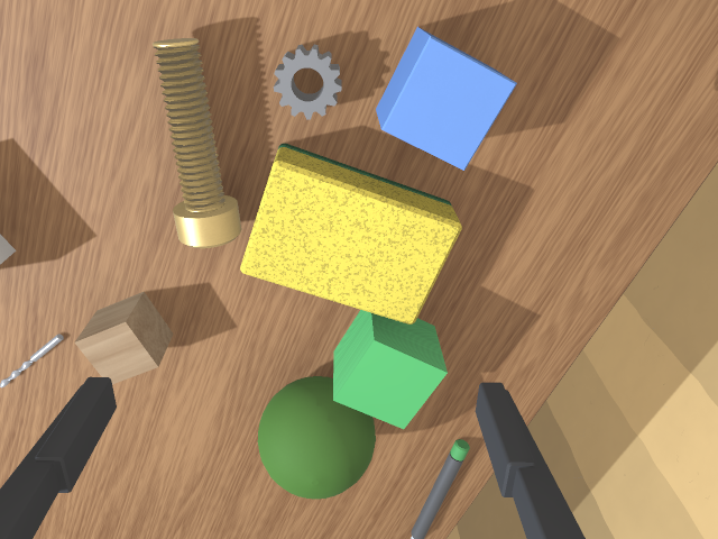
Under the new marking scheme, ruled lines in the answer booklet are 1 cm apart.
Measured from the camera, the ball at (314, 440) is 29 cm away.
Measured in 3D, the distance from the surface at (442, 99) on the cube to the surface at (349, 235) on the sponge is 7 cm.
